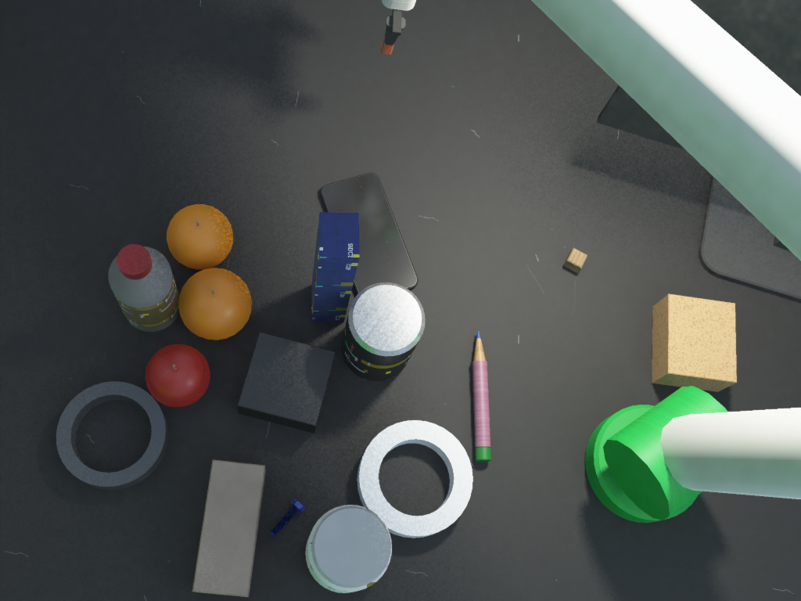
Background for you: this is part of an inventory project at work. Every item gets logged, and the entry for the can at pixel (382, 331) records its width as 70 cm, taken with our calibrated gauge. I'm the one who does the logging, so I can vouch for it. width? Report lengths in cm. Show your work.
70 cm can't be right, so I'll go by the picture.
Distance ≈ 87.9 cm
Edges: (346, 320), (417, 343)
Span in pixels = √((417 - 346)² + (343 - 320)²) = 75 px
Focal length ≈ 930 px
True span = distance · span in pixels / focal length = 87.9 · 75 / 930 = 7.1 cm
